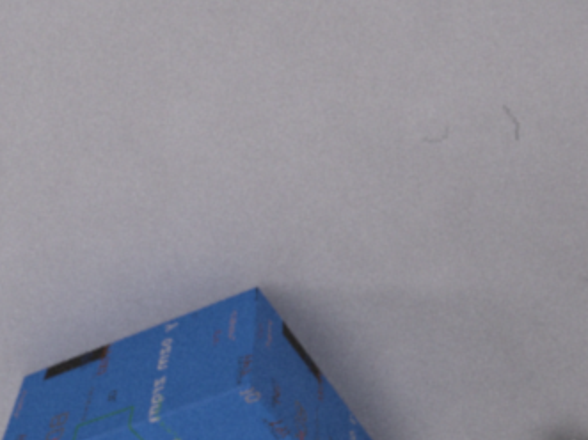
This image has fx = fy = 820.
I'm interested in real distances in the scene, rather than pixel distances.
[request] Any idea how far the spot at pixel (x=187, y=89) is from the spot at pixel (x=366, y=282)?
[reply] About 0.069 m.
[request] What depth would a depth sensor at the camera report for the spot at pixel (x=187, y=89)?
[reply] Somewhere near 0.178 m.
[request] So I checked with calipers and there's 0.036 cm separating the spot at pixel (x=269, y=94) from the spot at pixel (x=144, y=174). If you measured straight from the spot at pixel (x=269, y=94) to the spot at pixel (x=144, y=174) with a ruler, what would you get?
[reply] 0.036 cm can't be right. It looks like about 0.036 m.
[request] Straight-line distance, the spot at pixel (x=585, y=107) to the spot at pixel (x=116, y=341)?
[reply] roughly 0.133 m
